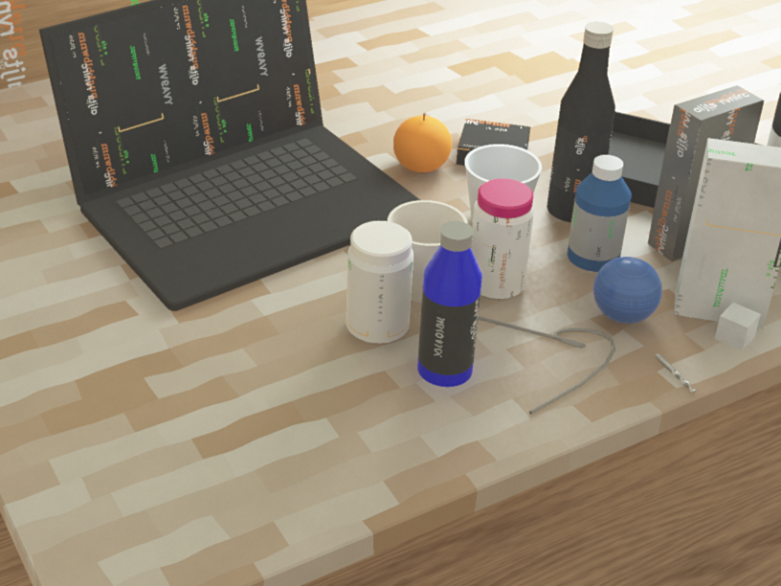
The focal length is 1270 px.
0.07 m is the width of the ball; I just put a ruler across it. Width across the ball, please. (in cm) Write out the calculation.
Real span = 7.0 cm (given)
Answer: 7.0 cm
